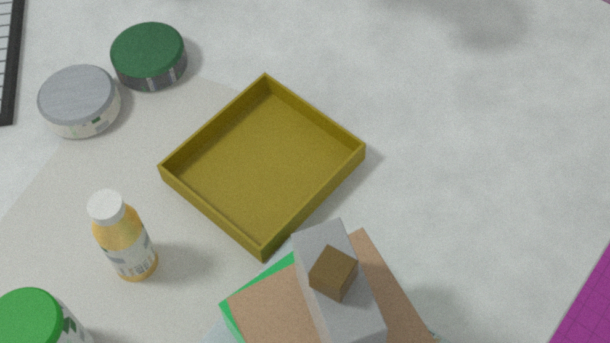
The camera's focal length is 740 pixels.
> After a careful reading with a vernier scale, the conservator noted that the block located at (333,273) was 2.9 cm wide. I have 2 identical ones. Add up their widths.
5.8 cm.
